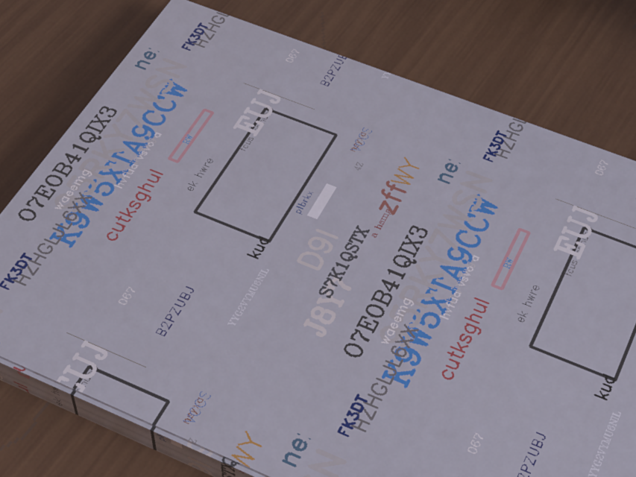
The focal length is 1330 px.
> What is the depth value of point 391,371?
About 0.299 m.
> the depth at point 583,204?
About 0.33 m.
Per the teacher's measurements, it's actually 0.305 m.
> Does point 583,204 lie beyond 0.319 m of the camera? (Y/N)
N.
